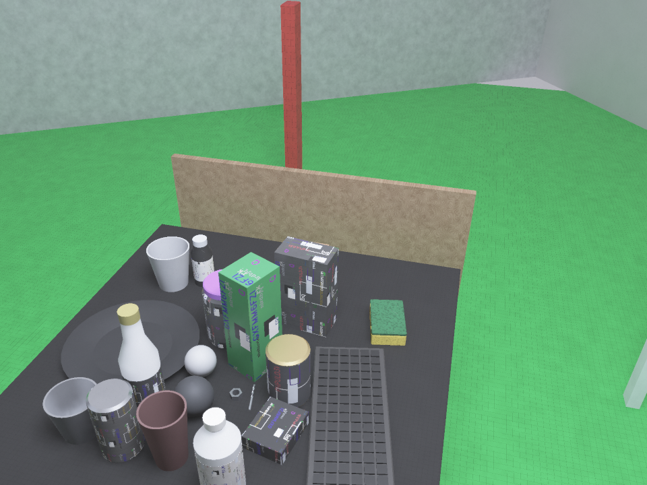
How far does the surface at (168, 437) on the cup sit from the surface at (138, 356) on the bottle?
12.8 centimetres
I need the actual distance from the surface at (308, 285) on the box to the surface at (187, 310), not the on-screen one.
28.7 centimetres
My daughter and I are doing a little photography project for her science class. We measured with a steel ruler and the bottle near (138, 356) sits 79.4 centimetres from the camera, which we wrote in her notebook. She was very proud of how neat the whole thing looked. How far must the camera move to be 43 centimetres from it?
36.4 centimetres
